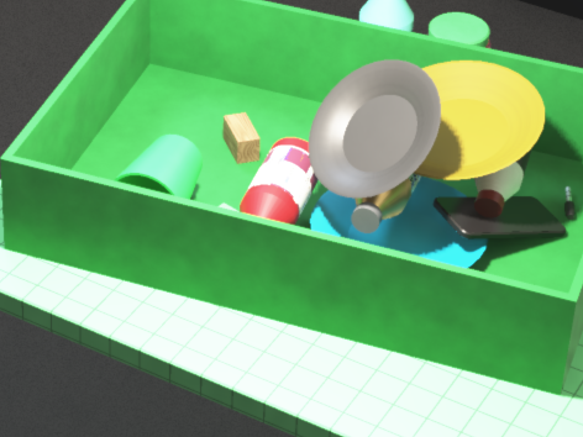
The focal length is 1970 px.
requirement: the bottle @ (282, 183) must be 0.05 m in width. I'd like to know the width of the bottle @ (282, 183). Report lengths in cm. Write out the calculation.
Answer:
Distance from the camera: about 207.1 cm
Endpoints: (259, 169), (309, 196)
Size in the image = sqrt((309 - 259)^2 + (196 - 169)^2) = 57 px
Real size = distance from the camera * size in the image / focal length = 207.1 * 57 / 1970 = 6.0 cm
